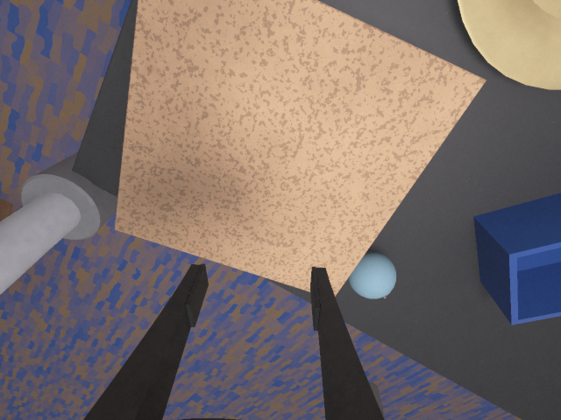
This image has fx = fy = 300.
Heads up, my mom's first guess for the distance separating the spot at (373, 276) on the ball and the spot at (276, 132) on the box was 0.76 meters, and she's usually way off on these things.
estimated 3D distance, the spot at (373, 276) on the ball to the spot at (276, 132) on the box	0.21 meters
